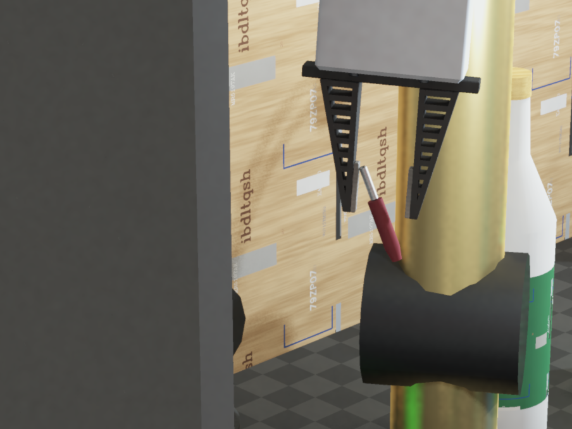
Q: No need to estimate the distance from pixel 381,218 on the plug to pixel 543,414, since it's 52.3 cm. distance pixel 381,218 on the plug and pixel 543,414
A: 52.3 cm
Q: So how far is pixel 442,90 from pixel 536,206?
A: approx. 46.4 cm
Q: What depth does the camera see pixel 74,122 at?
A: approx. 77.6 cm
